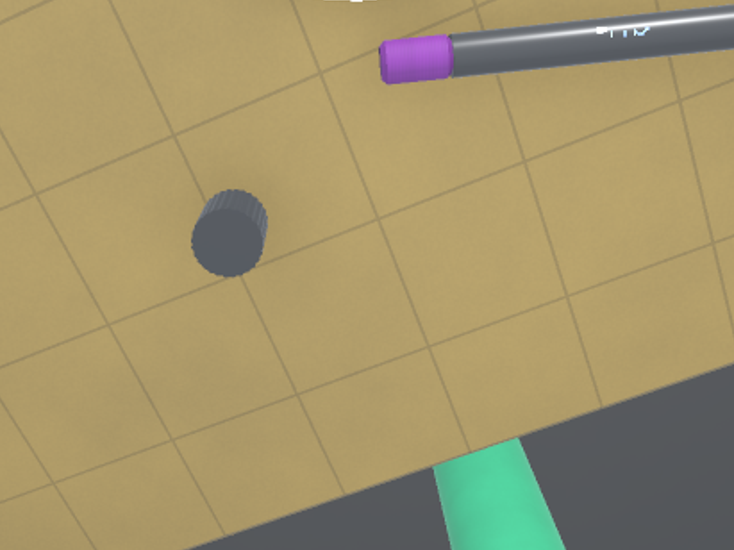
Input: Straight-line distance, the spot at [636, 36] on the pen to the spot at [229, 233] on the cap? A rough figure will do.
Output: 9 cm
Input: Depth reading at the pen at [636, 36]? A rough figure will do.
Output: 16 cm
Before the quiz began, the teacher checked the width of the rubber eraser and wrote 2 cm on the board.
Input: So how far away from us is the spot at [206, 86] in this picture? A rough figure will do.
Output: 17 cm
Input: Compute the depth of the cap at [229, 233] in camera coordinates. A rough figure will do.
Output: 17 cm
